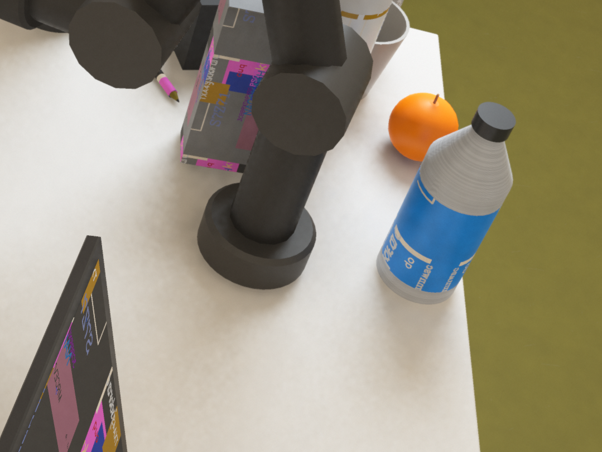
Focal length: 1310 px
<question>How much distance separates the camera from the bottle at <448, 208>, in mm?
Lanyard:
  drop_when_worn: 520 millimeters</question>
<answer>The distance from the camera to the bottle at <448, 208> is 988 millimeters.</answer>
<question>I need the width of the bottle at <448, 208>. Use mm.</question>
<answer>The bottle at <448, 208> measures 68 millimeters across.</answer>
